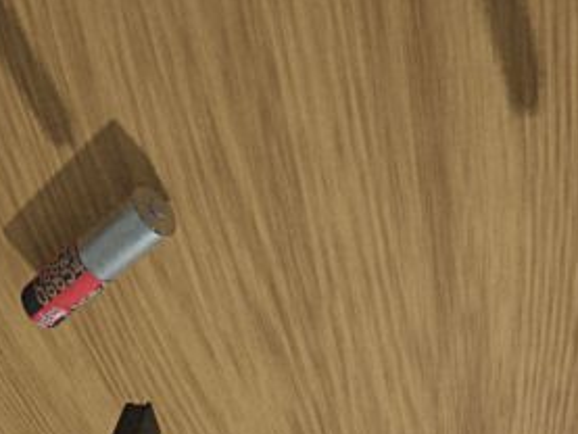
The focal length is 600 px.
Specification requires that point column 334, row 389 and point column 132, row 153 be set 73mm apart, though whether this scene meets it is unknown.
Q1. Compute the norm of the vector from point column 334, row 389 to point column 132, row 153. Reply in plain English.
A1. It comes to 90mm.

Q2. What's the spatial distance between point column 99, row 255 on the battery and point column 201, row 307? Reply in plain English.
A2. My estimate is 35mm.

